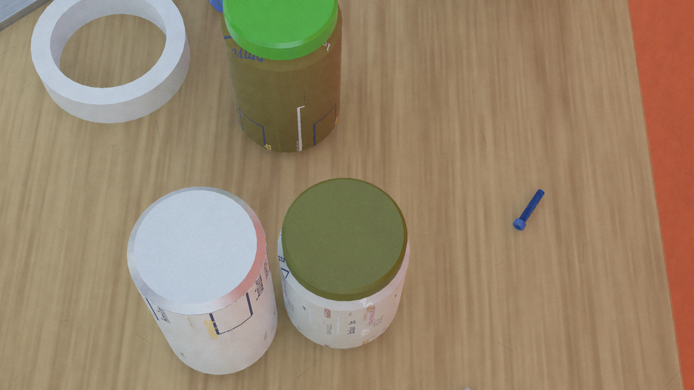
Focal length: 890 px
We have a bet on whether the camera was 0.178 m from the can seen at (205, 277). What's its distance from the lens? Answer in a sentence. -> The distance between the lens and the can seen at (205, 277) is 0.416 m.
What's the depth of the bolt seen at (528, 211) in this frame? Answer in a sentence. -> The depth at the bolt seen at (528, 211) is 0.563 m.
